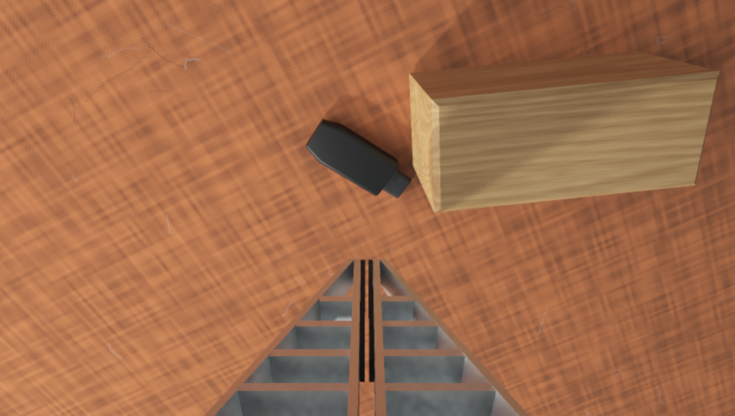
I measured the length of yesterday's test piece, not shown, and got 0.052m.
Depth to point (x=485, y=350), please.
0.2m
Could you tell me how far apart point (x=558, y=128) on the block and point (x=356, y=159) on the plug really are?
0.06m
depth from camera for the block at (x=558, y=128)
0.12m
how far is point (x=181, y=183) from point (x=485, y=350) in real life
0.13m
